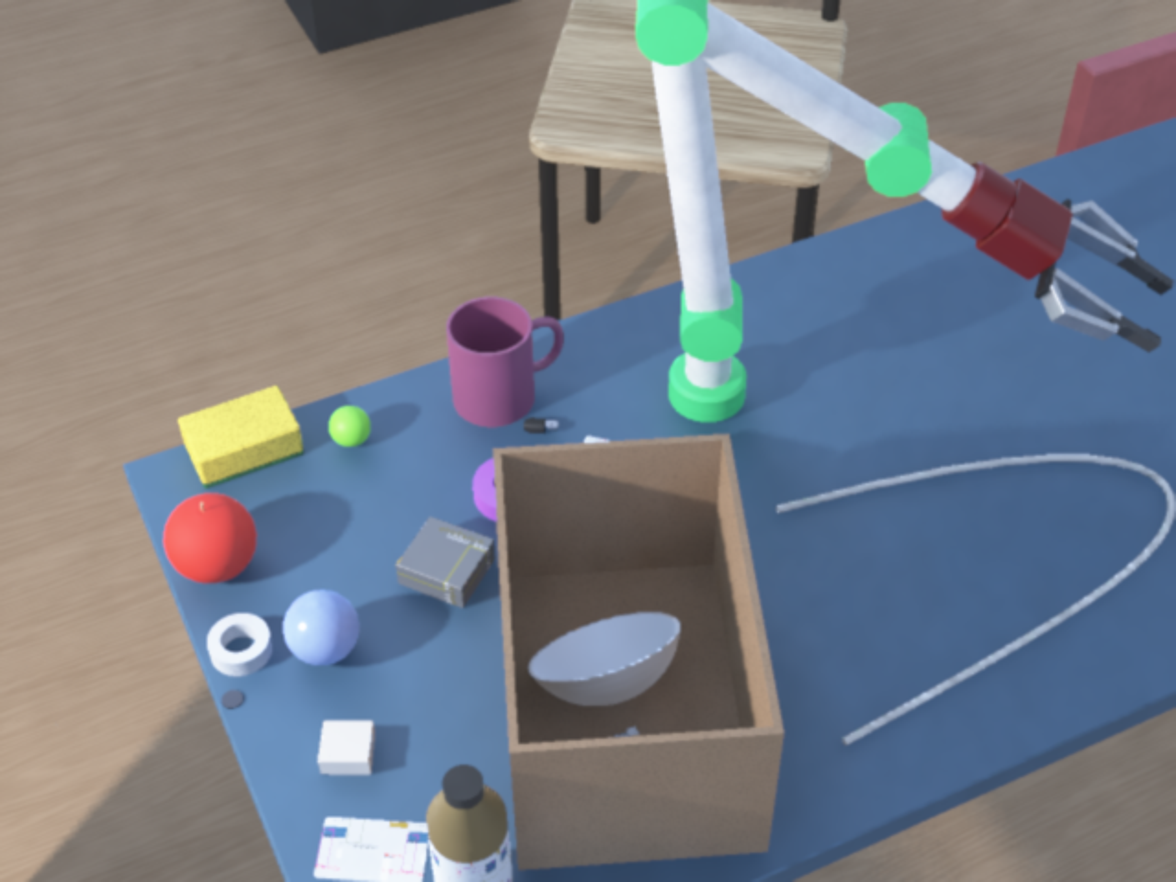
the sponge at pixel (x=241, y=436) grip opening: 0.07 m
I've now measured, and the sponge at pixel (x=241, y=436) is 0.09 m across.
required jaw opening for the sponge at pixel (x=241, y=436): 0.09 m
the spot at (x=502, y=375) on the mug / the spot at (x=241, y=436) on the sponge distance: 0.31 m
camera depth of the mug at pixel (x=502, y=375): 2.02 m
